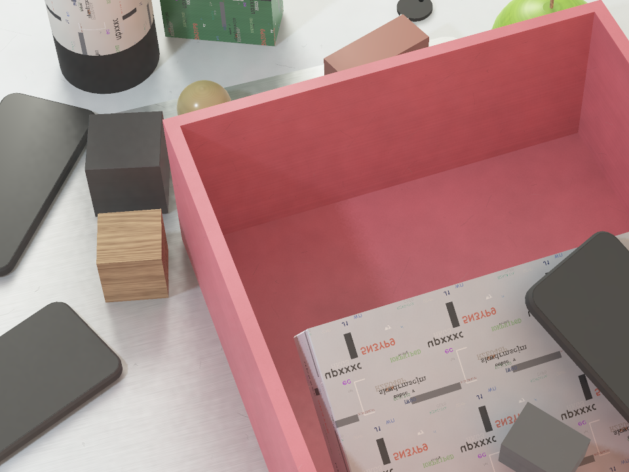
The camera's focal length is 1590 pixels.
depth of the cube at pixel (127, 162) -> about 1062 mm
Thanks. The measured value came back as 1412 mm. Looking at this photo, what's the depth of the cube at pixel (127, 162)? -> 1412 mm
